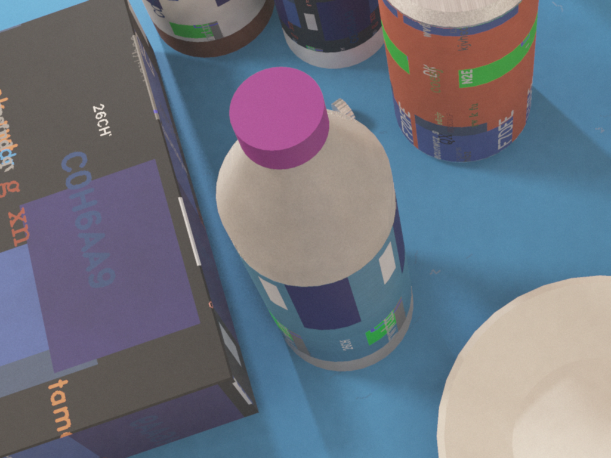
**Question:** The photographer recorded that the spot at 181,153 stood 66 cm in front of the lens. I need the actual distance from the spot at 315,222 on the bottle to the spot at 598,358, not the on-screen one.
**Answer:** ~21.5 cm

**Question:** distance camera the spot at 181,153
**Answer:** 66 cm

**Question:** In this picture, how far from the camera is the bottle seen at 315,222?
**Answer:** ~44.8 cm

